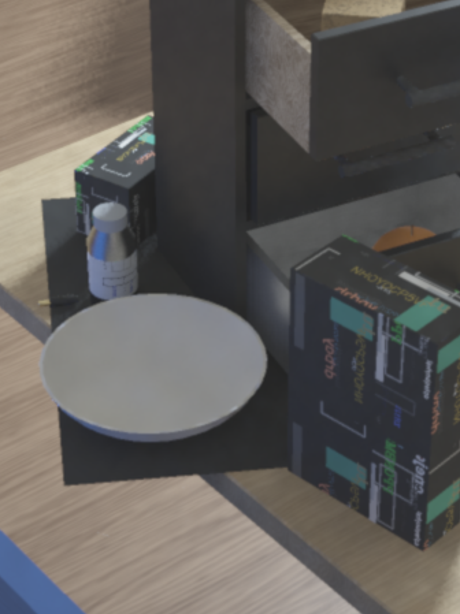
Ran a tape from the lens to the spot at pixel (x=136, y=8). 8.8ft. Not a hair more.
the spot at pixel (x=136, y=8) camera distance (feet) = 8.8
